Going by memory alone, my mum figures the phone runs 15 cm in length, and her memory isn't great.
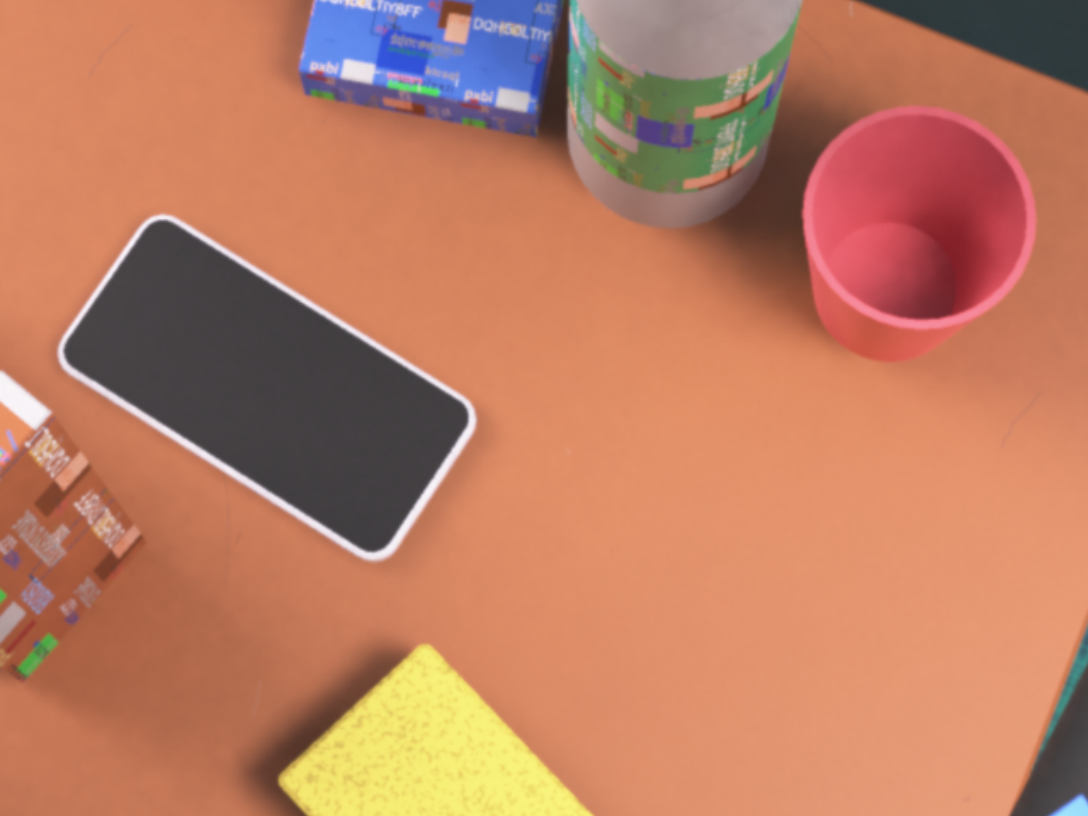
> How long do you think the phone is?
about 14.5 cm
